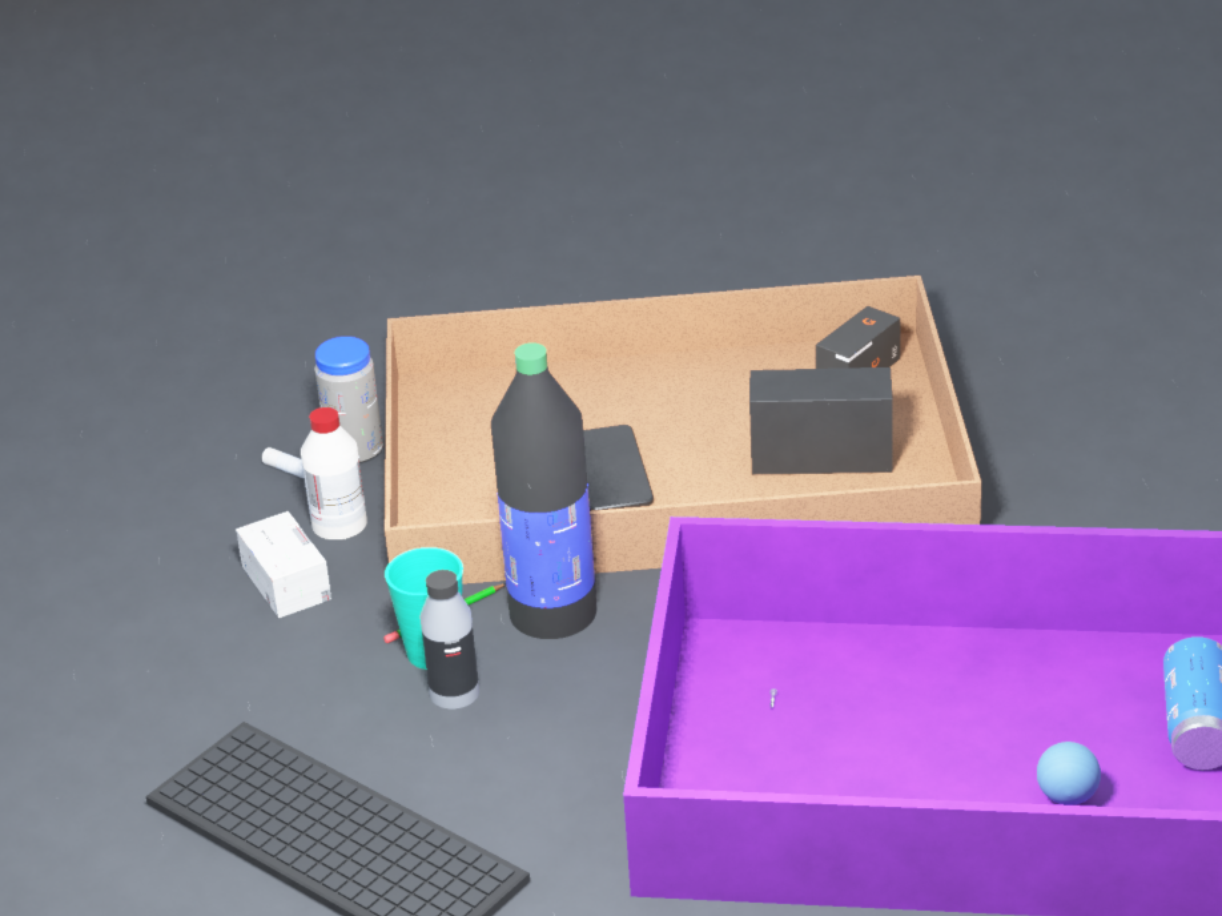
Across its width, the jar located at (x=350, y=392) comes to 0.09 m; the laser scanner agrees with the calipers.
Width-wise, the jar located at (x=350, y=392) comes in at 0.09 m.
